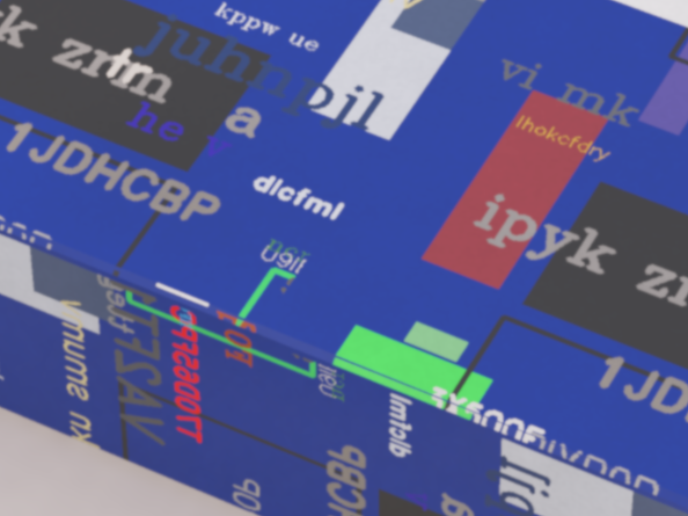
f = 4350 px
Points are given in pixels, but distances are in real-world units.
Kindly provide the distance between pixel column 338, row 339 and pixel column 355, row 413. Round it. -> It comes to 0.01m.
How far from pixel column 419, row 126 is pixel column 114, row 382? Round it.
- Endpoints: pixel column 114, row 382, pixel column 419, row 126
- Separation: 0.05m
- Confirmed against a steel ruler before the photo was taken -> 0.05m, as you mentioned.
